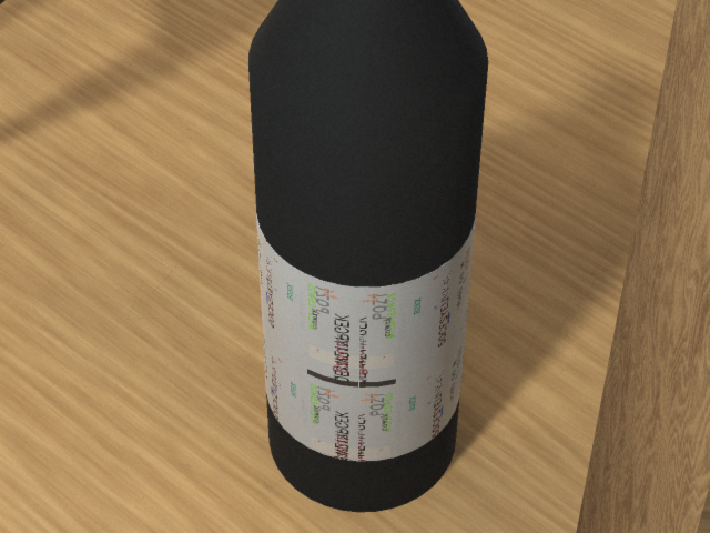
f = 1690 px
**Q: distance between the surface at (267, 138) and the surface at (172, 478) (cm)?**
22.1 cm

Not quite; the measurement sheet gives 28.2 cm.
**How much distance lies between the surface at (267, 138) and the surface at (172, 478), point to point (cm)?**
28.2 cm

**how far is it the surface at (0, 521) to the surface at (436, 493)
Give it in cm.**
25.2 cm

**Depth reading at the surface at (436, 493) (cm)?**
98.4 cm

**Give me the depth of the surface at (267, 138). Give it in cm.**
78.6 cm

